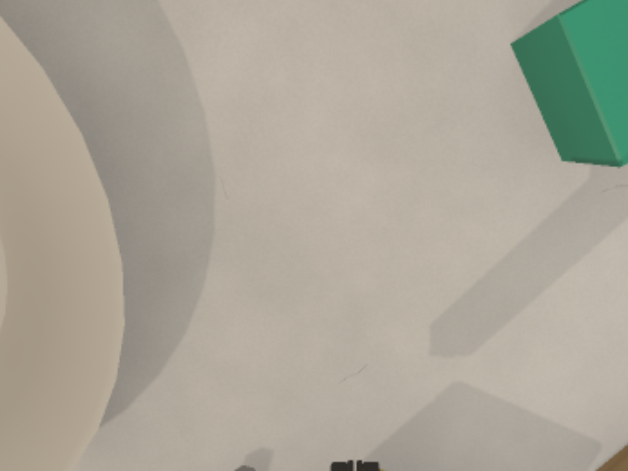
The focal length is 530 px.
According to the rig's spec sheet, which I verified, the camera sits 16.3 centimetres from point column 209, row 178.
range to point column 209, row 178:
16.3 centimetres.
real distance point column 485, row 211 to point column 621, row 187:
4.1 centimetres.
